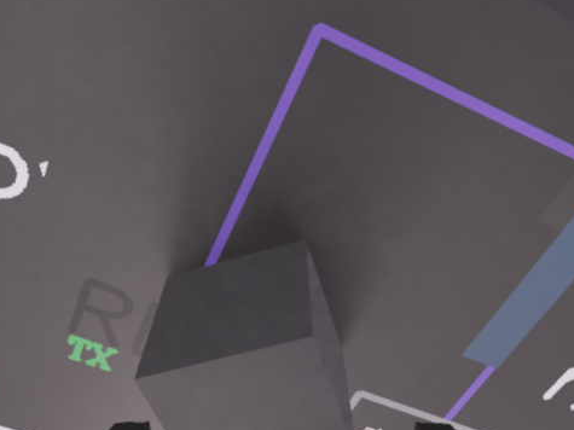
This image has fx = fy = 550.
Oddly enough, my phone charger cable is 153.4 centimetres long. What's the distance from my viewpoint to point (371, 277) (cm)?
approximately 19.2 centimetres
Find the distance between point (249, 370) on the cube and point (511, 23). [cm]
approximately 11.8 centimetres
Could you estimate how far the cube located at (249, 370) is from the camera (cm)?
approximately 14.5 centimetres
